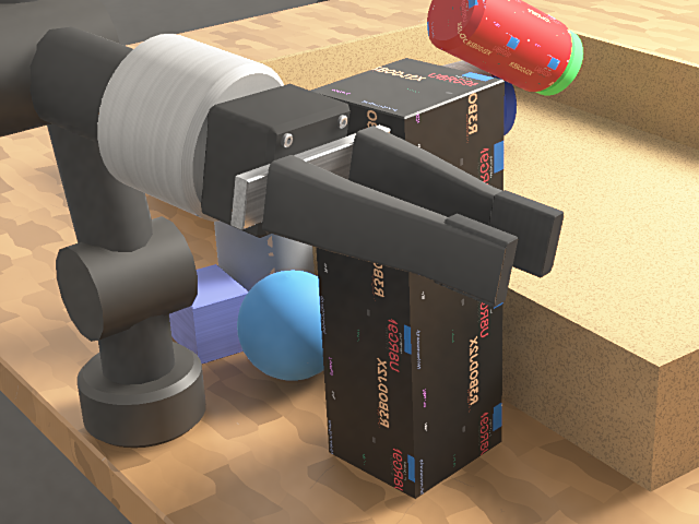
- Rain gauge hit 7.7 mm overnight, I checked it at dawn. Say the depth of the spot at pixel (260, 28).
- About 1529 mm.
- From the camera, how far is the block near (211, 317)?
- About 783 mm.
